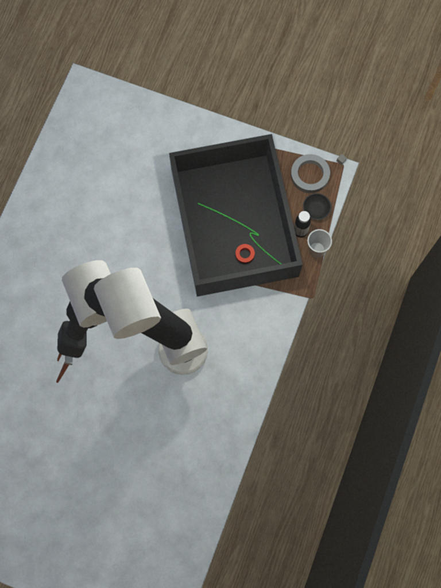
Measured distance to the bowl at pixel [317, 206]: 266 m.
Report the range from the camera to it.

About 266 cm, going by the photo. Is 266 m a typo?

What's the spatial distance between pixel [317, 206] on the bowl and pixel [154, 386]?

71 cm

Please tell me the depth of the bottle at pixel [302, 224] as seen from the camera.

254 cm

